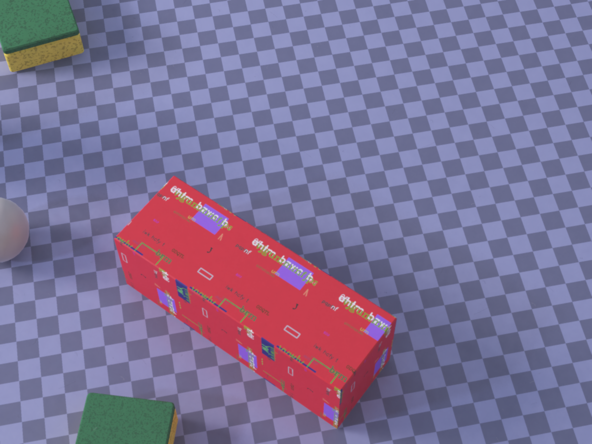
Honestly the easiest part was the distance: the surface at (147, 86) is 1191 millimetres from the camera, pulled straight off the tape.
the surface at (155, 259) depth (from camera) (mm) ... 975
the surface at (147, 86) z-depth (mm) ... 1191
